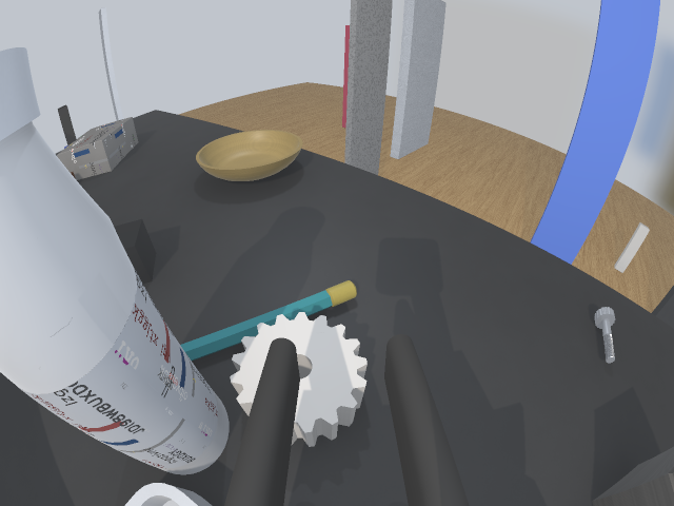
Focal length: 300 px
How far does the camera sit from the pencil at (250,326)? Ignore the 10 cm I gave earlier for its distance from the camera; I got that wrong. 13 cm
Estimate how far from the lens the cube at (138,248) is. 14.6 cm
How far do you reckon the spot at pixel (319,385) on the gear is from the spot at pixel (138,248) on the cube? 12.8 cm
